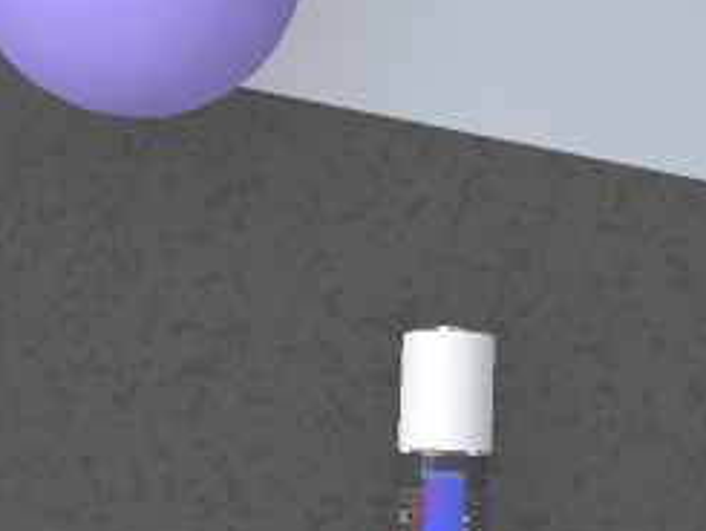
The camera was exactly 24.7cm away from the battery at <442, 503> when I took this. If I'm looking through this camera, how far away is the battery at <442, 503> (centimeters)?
24.7cm

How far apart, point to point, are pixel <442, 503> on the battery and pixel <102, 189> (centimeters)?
about 10.9cm

